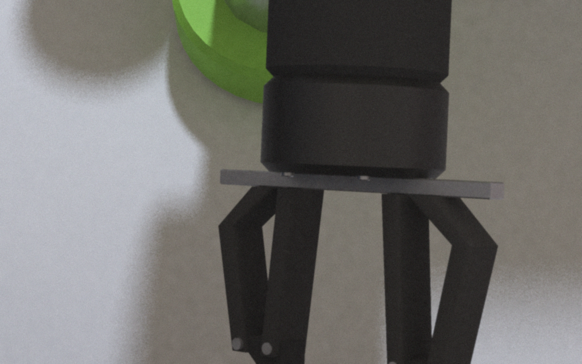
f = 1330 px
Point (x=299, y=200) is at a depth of 50 cm.
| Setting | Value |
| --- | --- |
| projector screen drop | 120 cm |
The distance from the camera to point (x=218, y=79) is 76 cm.
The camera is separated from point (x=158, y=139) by 76 cm.
